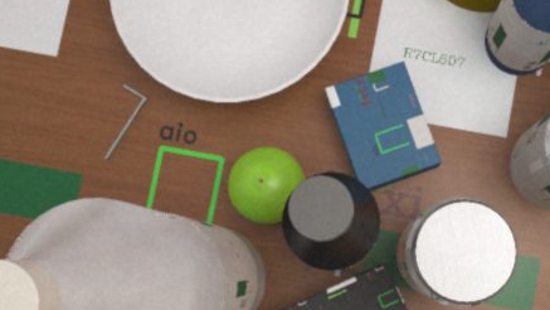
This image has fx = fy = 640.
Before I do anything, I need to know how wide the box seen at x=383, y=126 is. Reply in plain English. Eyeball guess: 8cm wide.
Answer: Looks like 7cm.
